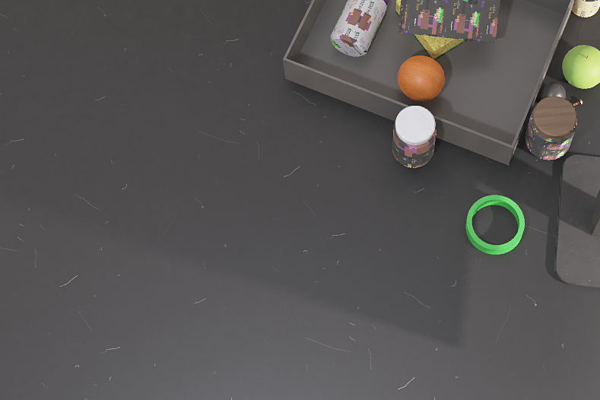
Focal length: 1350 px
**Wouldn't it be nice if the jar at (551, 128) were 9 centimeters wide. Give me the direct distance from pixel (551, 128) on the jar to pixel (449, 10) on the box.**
Around 26 centimeters.

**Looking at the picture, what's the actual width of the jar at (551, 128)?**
Around 7 centimeters.

